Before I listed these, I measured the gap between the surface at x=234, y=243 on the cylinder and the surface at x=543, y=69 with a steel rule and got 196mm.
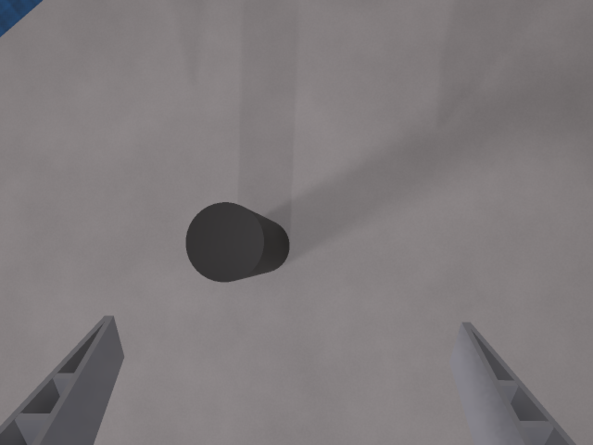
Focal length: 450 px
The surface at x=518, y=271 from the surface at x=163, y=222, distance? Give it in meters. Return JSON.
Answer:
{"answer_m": 0.196}
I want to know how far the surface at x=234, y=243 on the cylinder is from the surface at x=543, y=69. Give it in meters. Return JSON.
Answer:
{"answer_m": 0.196}
